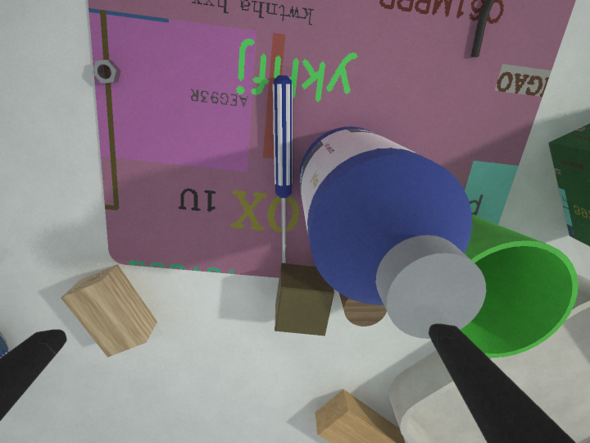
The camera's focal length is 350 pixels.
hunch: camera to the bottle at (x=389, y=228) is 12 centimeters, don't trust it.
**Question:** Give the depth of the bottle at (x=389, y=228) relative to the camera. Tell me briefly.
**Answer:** Roughly 11.9 centimeters.

